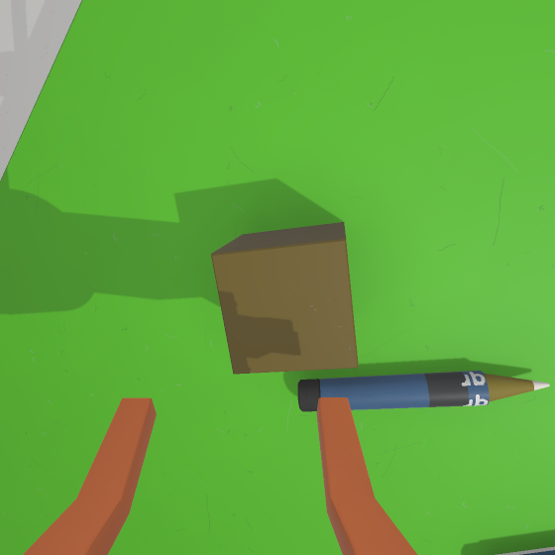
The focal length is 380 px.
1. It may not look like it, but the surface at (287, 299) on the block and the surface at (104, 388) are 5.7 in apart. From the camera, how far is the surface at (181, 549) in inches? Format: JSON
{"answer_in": 9.6}
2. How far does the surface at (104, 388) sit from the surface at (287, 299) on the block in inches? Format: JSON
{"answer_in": 5.7}
